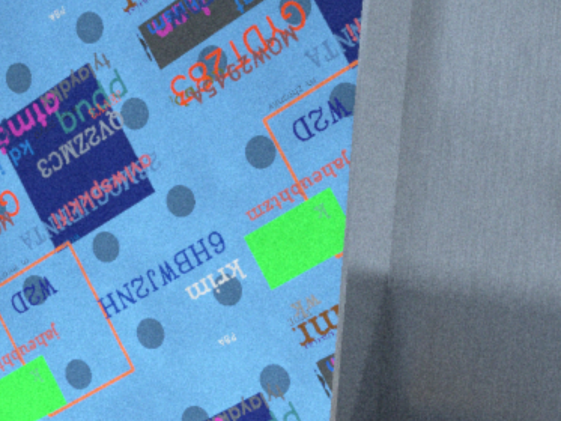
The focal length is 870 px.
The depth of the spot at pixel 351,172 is 35.2 centimetres.
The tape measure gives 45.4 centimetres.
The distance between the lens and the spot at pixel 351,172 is 45.4 centimetres.
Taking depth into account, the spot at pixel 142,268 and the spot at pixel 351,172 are 21.5 centimetres apart.
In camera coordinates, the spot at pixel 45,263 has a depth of 64.4 centimetres.
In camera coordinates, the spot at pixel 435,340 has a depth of 53.3 centimetres.
